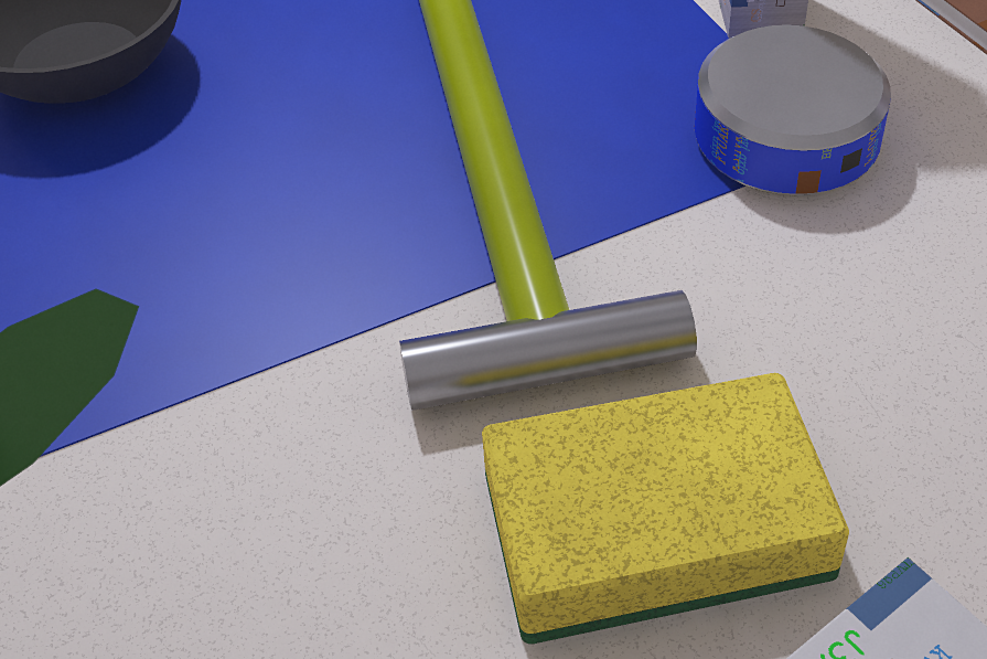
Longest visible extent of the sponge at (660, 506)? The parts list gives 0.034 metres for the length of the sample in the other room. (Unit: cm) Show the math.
Depth ≈ 46.3 cm
Opposite edges: (499, 536), (822, 468)
Apparent span = √((822 − 499)² + (536 − 468)²) = 330 px
Focal length ≈ 1380 px
Physical span = depth × apparent span / focal length = 46.3 × 330 / 1380 = 11.1 cm
